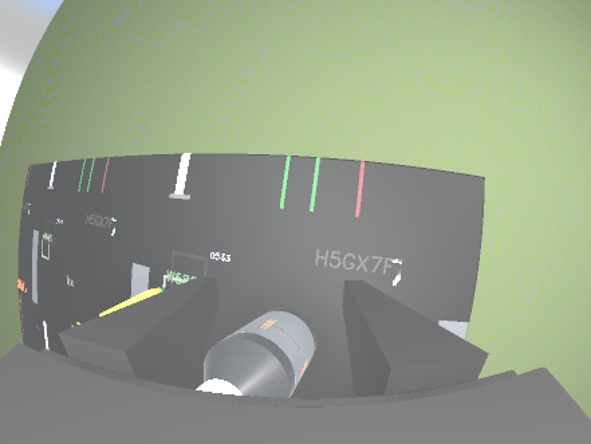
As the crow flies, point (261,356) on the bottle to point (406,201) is 6.8 inches.
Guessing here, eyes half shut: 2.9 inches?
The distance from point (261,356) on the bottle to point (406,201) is 6.8 inches.
